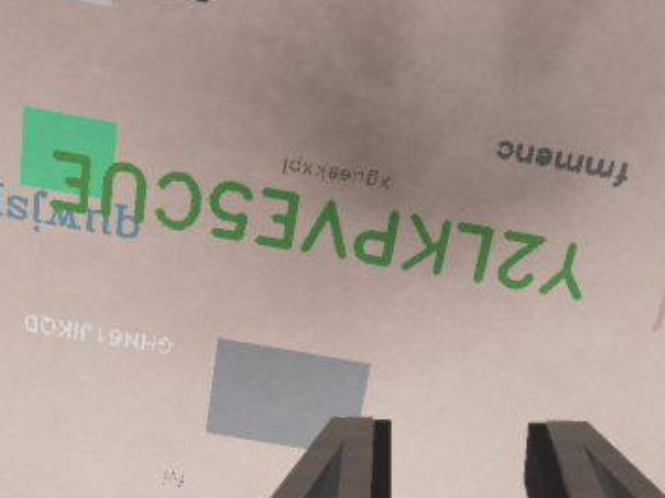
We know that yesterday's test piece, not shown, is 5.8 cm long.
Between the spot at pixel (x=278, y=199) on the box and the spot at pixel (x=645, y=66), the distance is 6 cm.
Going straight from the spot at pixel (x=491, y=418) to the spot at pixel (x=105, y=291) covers 7 cm.
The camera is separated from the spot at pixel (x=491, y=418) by 15 cm.
